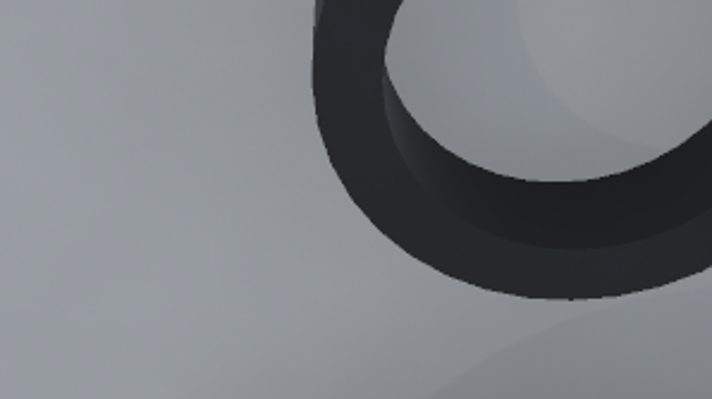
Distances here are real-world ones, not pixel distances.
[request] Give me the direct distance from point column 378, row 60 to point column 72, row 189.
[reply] 8 centimetres
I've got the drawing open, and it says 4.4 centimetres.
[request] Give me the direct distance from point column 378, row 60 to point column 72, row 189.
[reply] 4.4 centimetres
